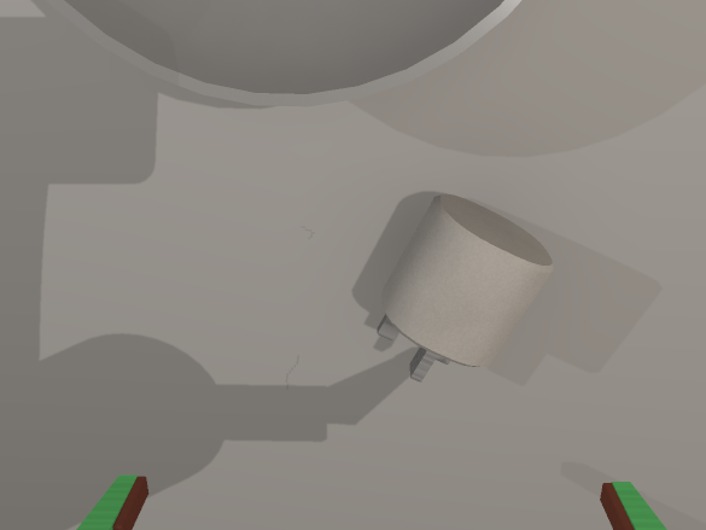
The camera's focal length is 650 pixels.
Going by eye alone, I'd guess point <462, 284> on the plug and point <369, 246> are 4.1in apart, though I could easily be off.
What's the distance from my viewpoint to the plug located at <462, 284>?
It's roughly 7.4in from the lens.
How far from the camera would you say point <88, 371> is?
Point <88, 371> sits about 9.9in away.
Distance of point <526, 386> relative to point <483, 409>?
I get 0.8in.
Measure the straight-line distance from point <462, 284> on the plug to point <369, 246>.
About 1.9in, straight-line.
